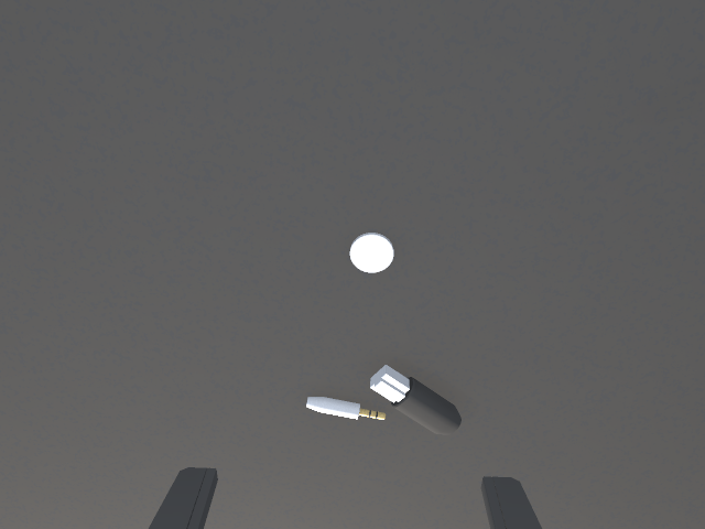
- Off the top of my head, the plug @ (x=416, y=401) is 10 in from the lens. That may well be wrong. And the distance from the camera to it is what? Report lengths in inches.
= 9.7
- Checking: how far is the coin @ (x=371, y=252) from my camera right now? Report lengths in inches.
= 8.7
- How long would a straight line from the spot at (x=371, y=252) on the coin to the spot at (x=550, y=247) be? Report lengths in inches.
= 2.9
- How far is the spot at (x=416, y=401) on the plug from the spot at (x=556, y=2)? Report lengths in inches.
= 6.8
